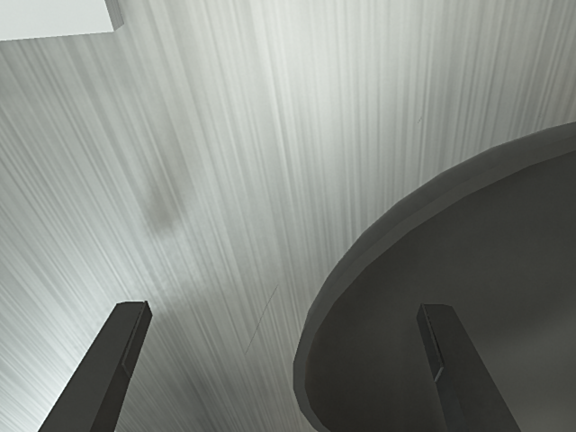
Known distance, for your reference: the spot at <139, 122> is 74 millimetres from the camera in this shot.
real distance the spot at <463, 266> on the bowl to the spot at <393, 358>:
37 millimetres
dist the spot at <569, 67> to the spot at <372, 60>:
39 millimetres
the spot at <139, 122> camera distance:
74 millimetres
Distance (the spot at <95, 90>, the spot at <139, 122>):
9 millimetres
